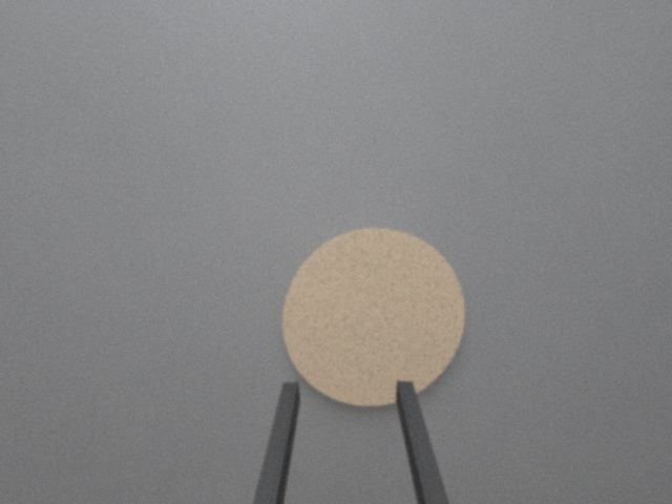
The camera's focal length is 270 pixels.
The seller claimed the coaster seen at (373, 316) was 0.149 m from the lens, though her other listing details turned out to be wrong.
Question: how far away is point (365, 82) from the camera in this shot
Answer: approx. 0.125 m

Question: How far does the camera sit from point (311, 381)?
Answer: approx. 0.138 m

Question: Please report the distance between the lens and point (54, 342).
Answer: approx. 0.129 m

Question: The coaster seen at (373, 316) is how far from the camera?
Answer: approx. 0.136 m

